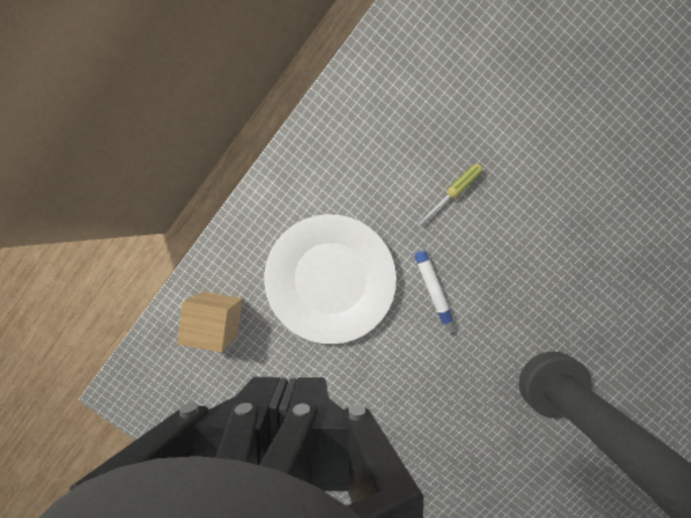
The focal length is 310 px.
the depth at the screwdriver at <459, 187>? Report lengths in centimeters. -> 38.5
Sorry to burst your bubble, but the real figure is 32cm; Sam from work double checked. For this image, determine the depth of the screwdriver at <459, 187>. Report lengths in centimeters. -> 32
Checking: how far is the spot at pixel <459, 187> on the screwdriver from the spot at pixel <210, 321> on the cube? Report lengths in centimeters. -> 28.9
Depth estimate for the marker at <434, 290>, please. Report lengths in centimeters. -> 33.4
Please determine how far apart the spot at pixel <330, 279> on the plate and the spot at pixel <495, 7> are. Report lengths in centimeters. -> 32.5
